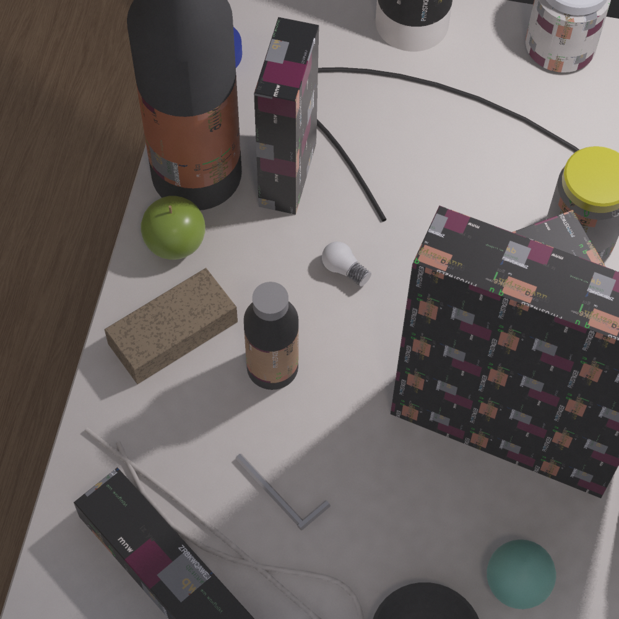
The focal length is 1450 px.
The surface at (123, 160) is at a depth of 231cm.
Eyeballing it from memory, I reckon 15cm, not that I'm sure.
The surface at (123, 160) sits 231cm from the camera.
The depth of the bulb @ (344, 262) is 134cm.
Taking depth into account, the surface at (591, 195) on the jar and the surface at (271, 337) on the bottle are 31cm apart.
